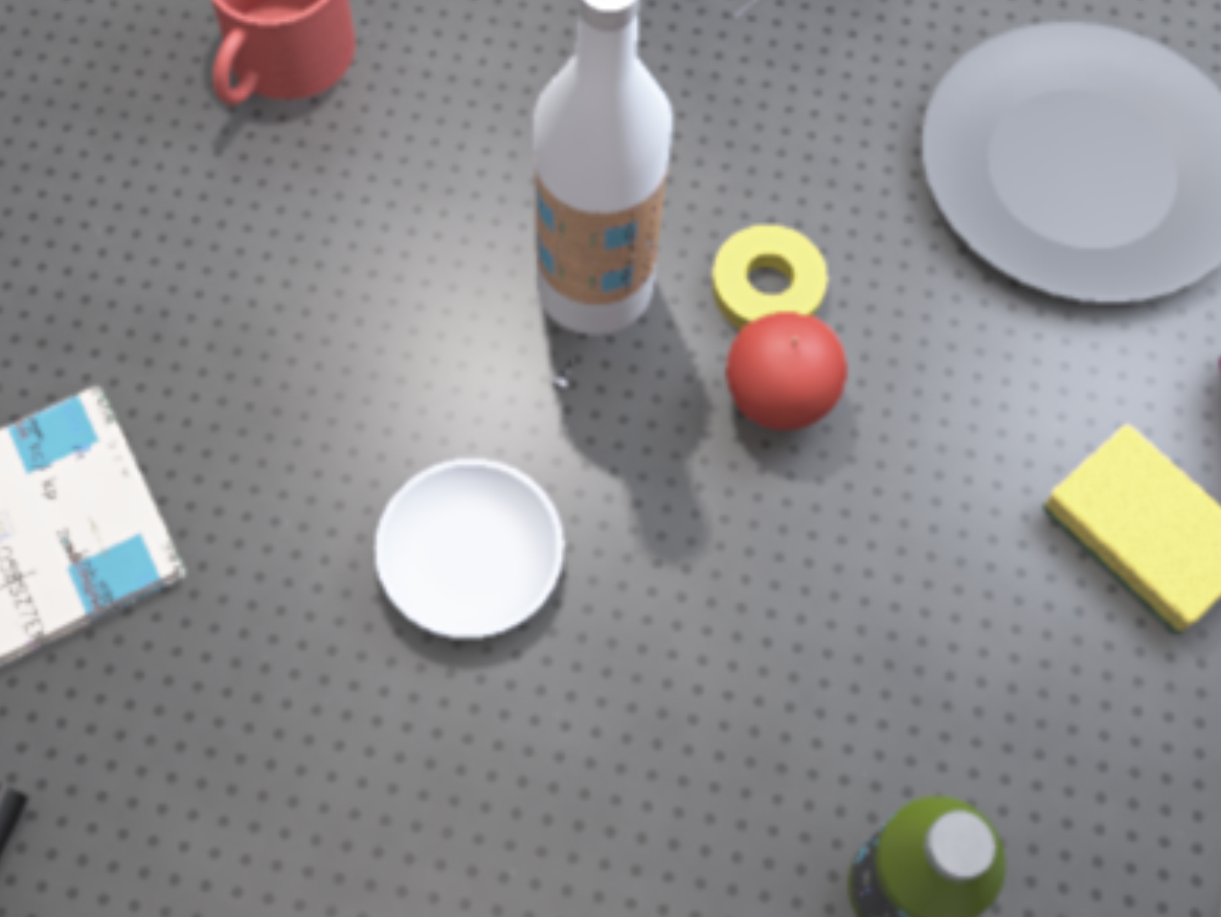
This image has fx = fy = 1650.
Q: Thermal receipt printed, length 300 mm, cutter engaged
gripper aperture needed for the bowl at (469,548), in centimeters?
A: 10.9cm
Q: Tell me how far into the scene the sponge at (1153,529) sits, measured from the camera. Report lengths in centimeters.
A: 97.2cm
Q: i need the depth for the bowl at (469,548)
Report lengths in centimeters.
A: 99.3cm
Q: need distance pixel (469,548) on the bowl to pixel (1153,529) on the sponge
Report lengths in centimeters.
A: 40.5cm
